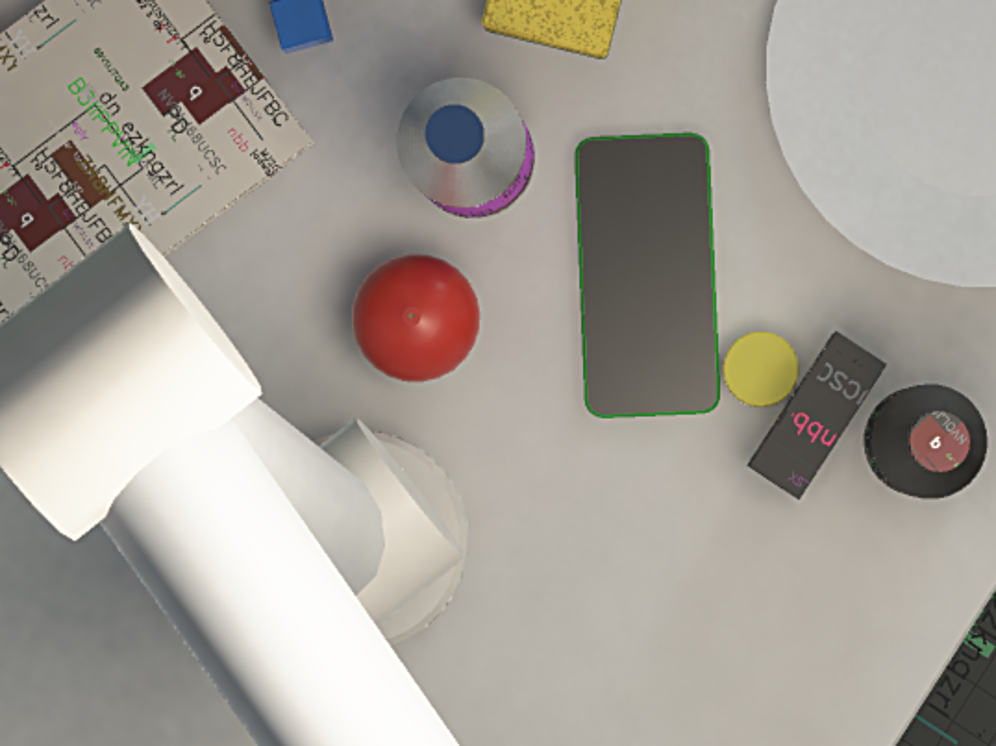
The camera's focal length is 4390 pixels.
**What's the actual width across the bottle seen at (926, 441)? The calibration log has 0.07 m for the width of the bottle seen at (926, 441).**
0.07 m.

